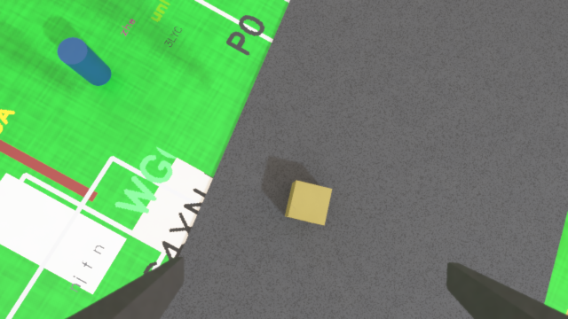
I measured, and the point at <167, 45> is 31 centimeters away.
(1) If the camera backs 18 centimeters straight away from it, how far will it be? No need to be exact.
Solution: 49 centimeters.
